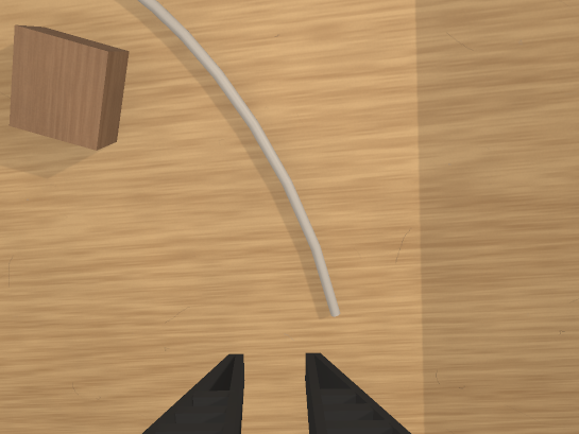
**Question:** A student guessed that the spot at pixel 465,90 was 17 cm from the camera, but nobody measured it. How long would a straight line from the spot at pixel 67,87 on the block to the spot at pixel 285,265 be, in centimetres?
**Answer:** I'd say 12.7 cm.

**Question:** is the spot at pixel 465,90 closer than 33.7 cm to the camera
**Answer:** Yes.

